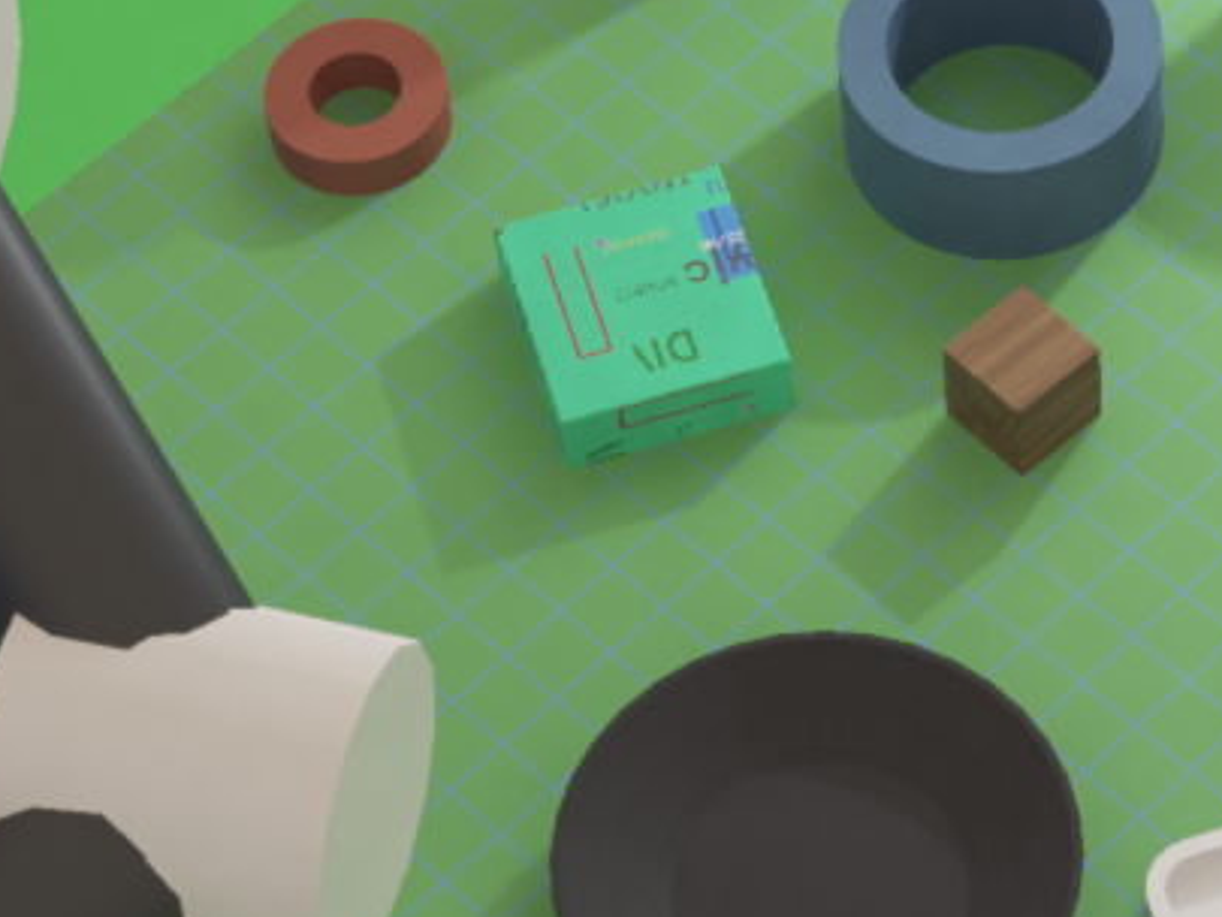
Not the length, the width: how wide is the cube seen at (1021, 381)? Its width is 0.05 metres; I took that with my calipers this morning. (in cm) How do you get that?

True size = 5.0 cm (your figure)
There's nothing to calculate: the width is 5.0 cm.
